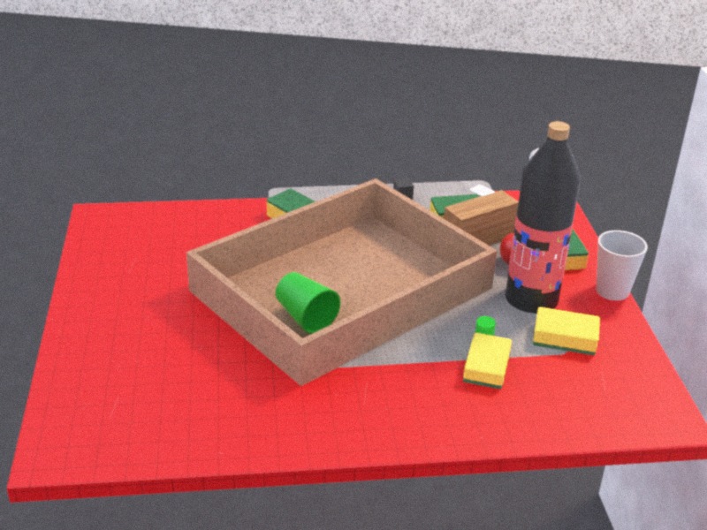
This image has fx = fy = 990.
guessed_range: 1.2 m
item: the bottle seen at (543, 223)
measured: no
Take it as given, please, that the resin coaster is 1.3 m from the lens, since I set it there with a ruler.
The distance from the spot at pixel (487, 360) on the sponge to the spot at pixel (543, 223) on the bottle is 0.2 m.
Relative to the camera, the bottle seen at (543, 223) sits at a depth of 1.5 m.
